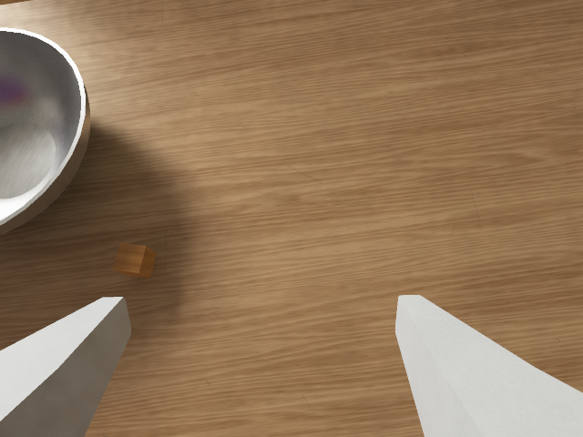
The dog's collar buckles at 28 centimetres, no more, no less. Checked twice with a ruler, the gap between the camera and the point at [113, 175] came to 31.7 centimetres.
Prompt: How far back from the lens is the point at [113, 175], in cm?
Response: The camera is 31.7 centimetres from the point at [113, 175].

